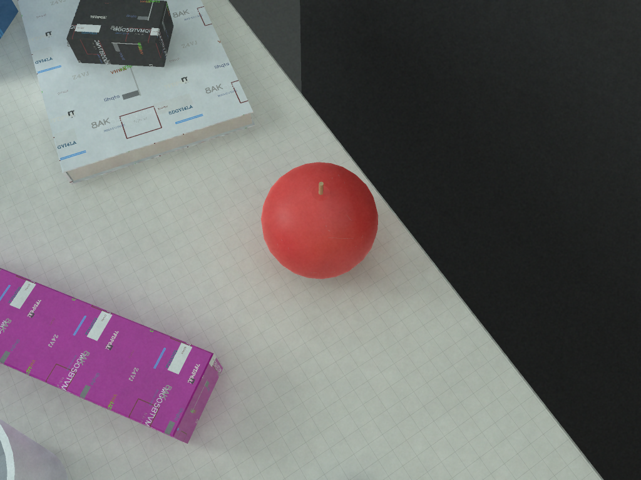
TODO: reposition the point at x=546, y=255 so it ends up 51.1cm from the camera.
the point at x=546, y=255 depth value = 64.4cm
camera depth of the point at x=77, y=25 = 39.8cm
